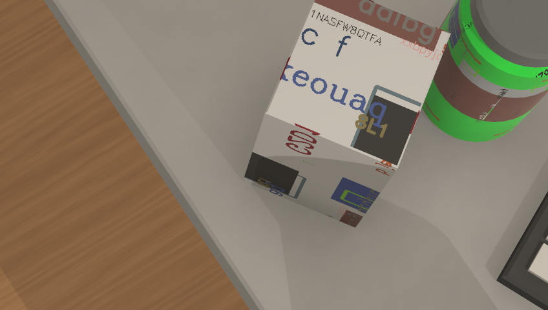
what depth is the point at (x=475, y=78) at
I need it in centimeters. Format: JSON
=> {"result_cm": 69.3}
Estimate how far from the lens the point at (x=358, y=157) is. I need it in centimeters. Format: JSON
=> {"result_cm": 65.2}
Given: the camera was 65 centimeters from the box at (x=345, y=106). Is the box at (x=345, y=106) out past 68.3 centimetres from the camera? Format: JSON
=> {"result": false}
